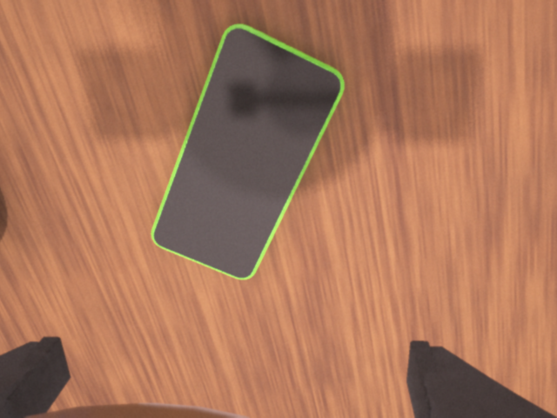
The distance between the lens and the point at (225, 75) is 262 millimetres.
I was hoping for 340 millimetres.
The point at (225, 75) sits 262 millimetres from the camera.
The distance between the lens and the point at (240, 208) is 294 millimetres.
